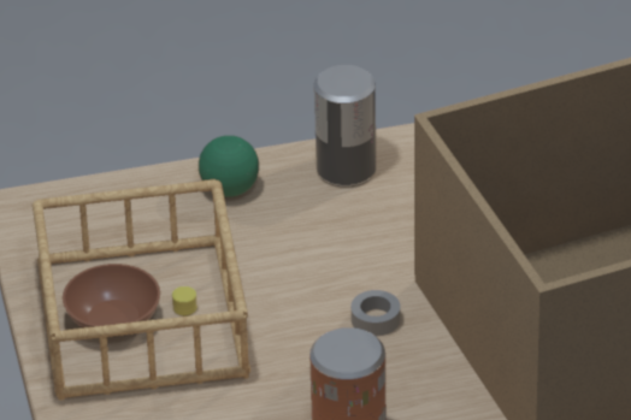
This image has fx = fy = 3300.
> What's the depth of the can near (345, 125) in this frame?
approx. 353 centimeters
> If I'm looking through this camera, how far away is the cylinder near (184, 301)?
approx. 342 centimeters
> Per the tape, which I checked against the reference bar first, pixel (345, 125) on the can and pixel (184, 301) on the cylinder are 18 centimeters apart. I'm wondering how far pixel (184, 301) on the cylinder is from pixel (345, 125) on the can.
18 centimeters
